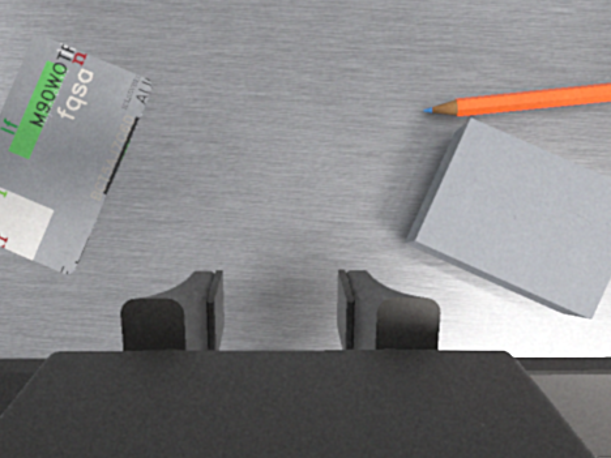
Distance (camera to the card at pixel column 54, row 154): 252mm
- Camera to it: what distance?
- According to the information above, 252mm.
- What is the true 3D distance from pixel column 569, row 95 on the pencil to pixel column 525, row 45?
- 28mm
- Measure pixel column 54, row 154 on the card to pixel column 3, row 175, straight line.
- I get 23mm.
